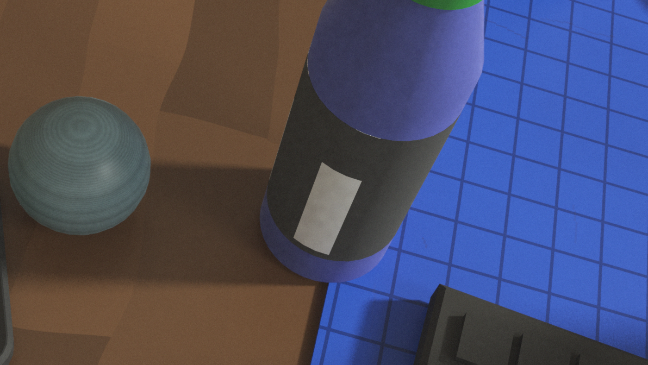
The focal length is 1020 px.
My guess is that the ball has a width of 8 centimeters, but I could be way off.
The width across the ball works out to 4 centimeters.
